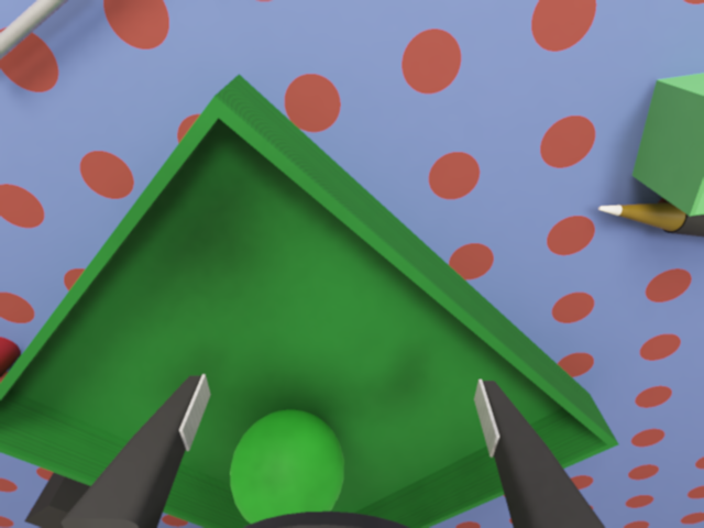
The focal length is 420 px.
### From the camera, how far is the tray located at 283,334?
197 mm

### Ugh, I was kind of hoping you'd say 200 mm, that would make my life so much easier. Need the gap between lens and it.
197 mm

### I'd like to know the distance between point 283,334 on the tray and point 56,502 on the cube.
176 mm

